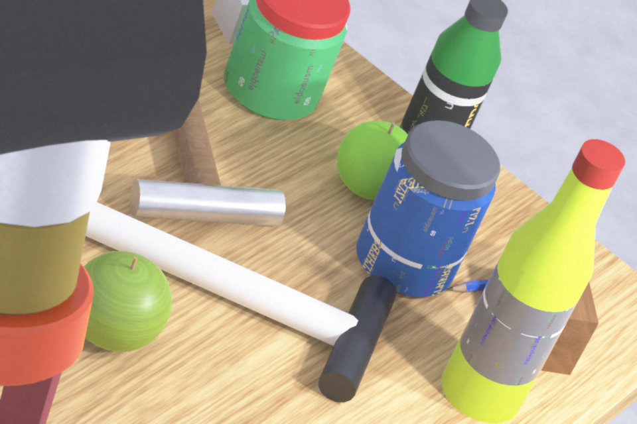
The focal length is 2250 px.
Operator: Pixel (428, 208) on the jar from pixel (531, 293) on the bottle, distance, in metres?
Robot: 0.12 meters.
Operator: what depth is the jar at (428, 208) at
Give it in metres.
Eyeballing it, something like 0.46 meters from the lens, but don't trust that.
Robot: 1.58 meters.
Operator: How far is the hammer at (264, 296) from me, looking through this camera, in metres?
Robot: 1.57 meters.
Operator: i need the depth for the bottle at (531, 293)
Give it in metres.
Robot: 1.49 meters.
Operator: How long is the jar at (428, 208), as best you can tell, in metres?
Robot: 0.12 meters.
